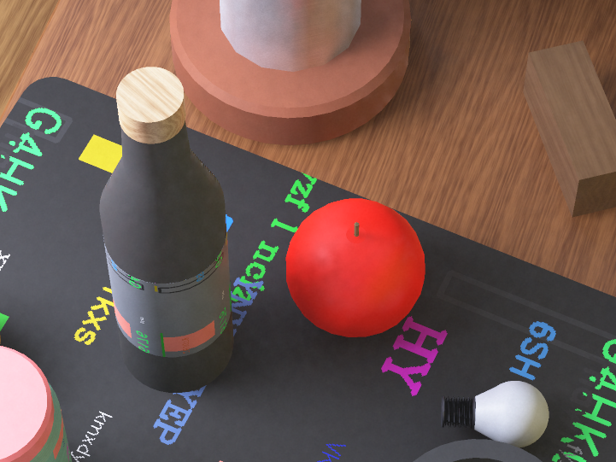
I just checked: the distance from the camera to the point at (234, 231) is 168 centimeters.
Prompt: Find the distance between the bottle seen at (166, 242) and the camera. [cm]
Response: approximately 144 centimeters

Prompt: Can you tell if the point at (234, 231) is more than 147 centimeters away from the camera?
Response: yes

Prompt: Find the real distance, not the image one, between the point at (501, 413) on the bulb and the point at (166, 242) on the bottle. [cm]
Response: approximately 28 centimeters

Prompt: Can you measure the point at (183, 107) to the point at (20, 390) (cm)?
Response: approximately 22 centimeters

